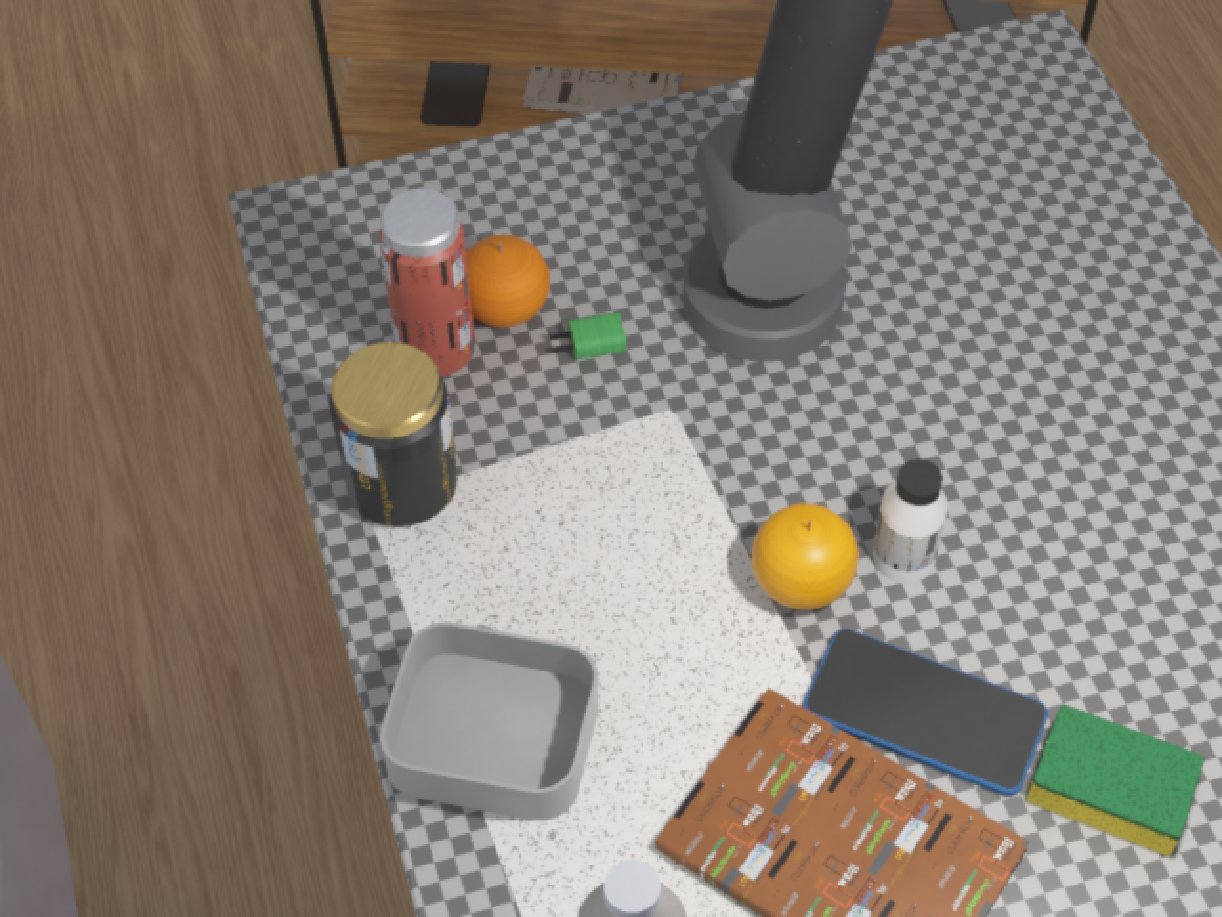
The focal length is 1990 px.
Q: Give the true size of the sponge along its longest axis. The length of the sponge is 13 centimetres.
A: 13 centimetres
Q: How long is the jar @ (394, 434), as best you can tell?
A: approximately 18 centimetres
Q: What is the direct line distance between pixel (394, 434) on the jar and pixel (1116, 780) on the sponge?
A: approximately 70 centimetres
